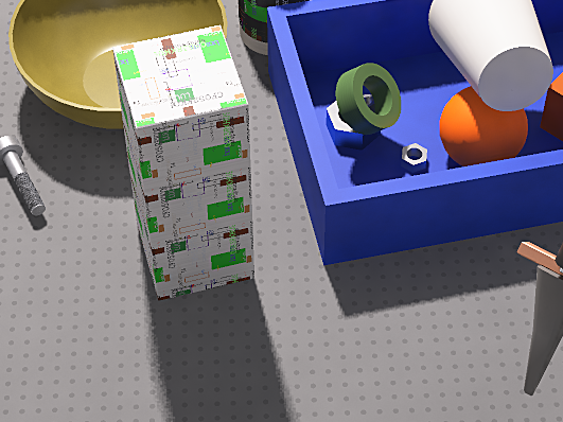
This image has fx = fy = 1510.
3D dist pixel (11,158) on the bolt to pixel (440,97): 347 millimeters
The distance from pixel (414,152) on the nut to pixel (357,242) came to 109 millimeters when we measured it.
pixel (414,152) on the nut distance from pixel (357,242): 109 millimeters
